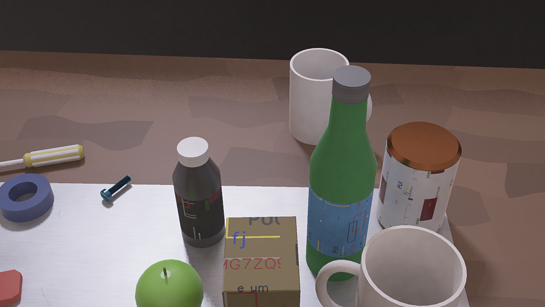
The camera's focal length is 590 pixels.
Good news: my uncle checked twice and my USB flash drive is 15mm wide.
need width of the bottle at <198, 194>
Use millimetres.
47mm
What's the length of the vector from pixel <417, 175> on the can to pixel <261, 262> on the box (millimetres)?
197mm
